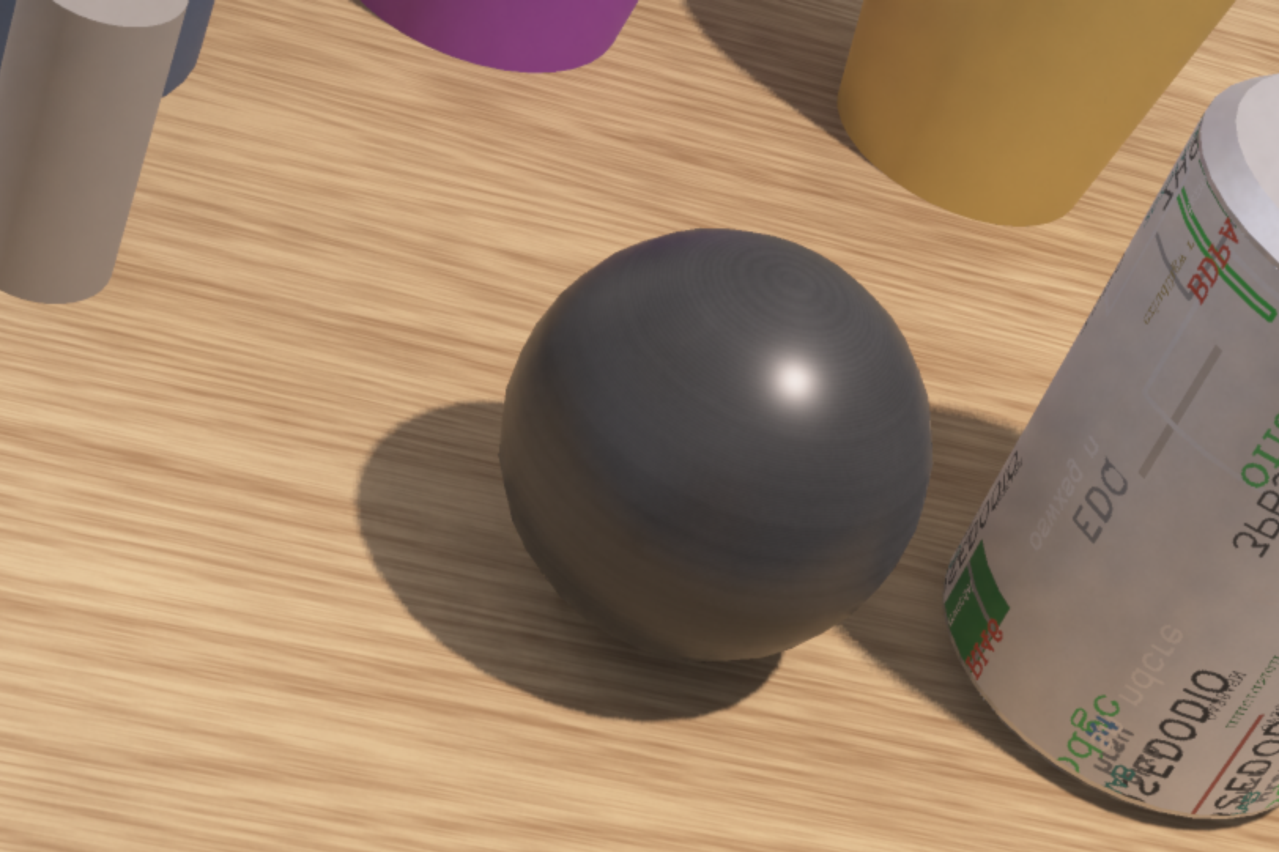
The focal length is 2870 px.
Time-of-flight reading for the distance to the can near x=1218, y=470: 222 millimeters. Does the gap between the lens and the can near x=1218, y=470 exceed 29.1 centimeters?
nope
